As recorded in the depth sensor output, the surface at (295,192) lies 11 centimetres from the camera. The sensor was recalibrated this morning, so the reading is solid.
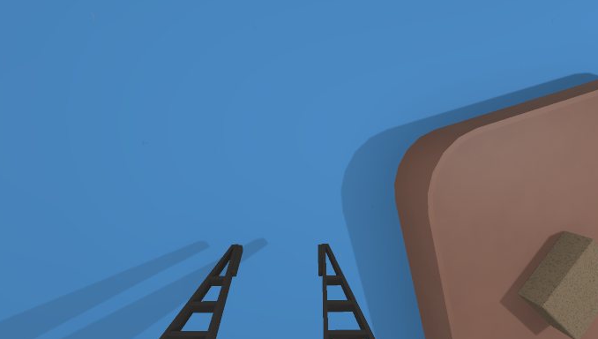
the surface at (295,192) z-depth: 11 centimetres
